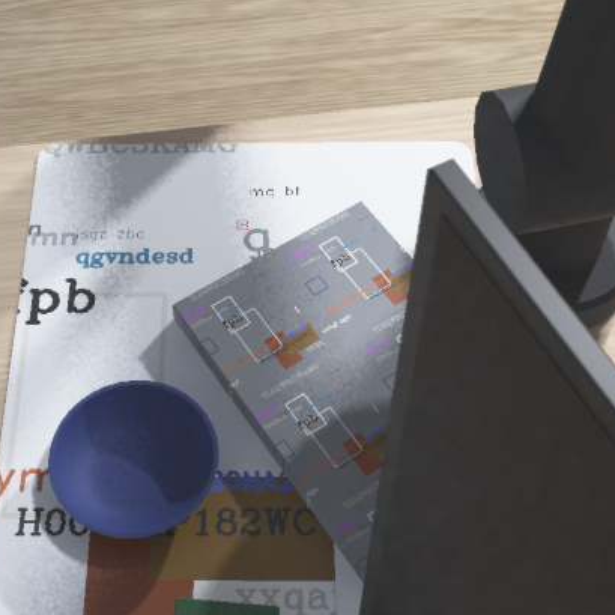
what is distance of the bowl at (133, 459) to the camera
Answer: approx. 30.9 in
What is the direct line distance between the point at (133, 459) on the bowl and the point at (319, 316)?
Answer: approx. 5.8 in
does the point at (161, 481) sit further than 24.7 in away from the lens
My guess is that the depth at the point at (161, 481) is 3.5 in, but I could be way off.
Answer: yes
